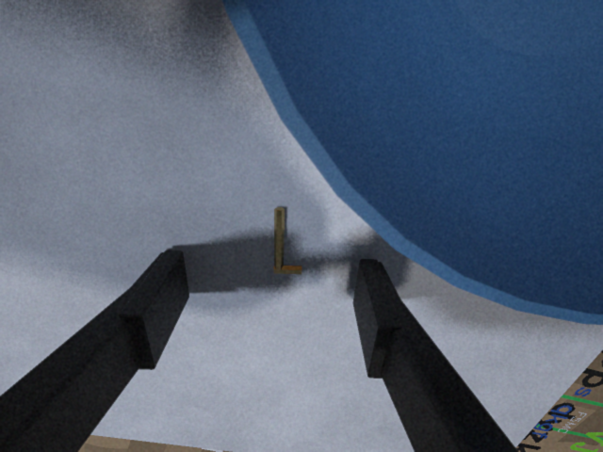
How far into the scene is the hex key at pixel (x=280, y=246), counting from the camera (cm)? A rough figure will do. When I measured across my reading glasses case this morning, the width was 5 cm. ~14 cm
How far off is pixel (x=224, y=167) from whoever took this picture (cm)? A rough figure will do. ~13 cm
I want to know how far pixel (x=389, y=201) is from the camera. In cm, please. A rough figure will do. ~7 cm
